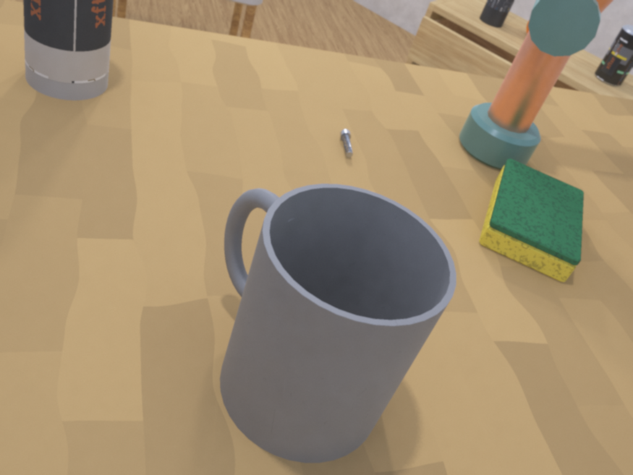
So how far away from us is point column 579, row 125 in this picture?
719 millimeters
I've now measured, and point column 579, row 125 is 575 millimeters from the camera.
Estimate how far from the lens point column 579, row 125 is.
575 millimeters
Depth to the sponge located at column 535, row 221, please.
393 millimeters
